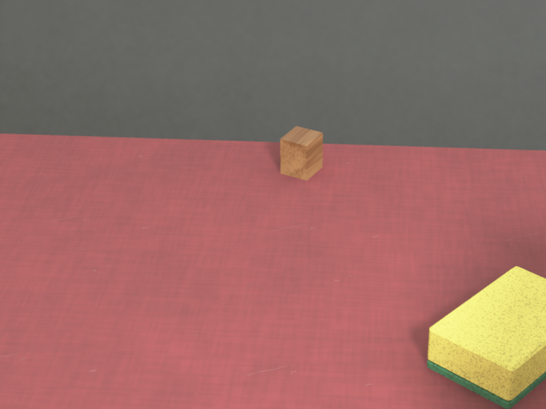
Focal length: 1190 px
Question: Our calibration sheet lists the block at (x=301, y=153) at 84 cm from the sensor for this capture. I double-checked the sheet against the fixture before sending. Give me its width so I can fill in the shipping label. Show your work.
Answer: Distance ≈ 84.0 cm (given)
Edge pixels: (280, 152), (322, 153)
Size in the image = √((322 - 280)² + (153 - 152)²) = 42 px
True size = distance × size in the image / focal length = 84.0 × 42 / 1190 = 3.0 cm
